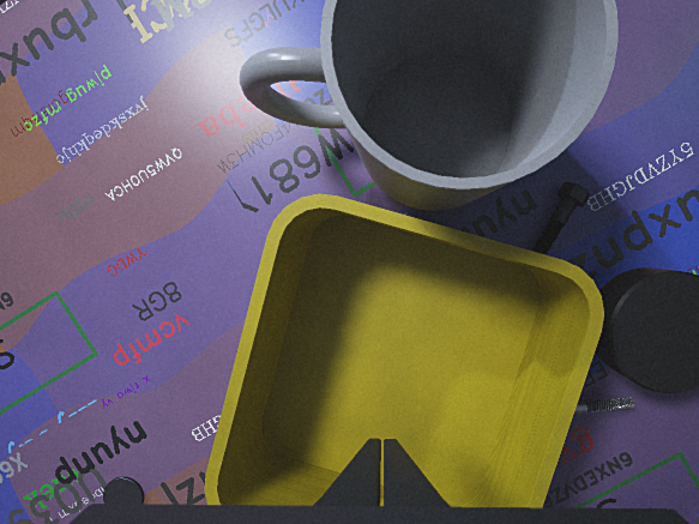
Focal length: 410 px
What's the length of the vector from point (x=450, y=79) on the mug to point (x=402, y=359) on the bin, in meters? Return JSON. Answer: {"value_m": 0.143}
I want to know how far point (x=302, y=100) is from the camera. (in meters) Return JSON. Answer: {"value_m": 0.216}
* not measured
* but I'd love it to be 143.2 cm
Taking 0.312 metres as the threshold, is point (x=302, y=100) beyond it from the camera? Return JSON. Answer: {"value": false}
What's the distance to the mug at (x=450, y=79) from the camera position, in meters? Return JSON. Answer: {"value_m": 0.202}
